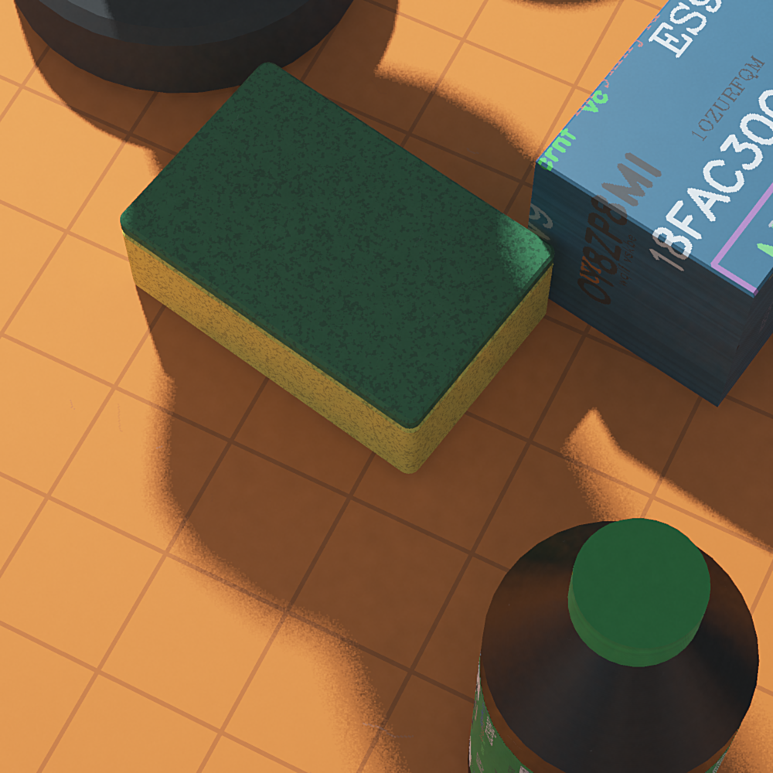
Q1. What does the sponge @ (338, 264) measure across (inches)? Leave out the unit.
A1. 3.2

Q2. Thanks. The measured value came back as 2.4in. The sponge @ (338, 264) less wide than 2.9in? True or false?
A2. true

